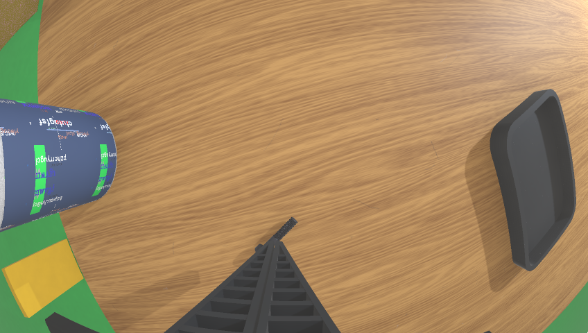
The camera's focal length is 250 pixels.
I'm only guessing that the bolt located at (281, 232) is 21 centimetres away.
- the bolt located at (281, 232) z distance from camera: 16.4 centimetres.
